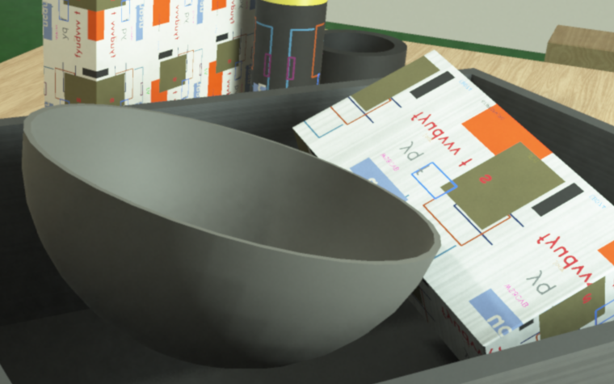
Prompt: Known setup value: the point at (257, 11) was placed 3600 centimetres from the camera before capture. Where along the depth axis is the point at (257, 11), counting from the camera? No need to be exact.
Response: 3600 centimetres can't be right. It looks like about 92 centimetres.

